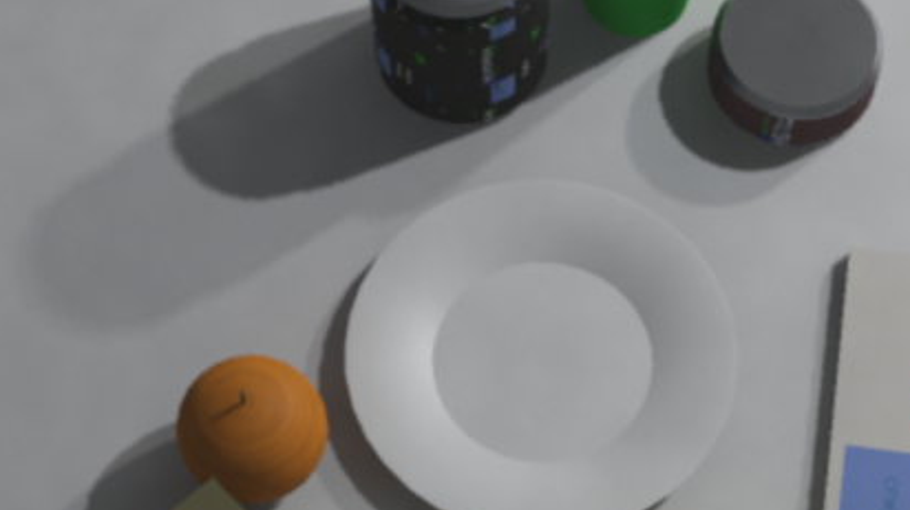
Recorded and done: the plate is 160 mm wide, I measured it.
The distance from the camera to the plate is 922 mm.
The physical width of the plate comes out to 160 mm.
